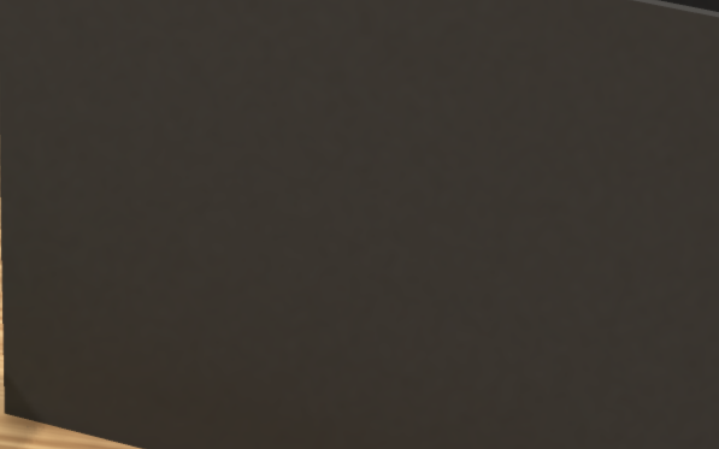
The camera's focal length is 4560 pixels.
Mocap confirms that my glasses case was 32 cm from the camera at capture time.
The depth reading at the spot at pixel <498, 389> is 163 cm.
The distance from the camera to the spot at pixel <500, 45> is 157 cm.
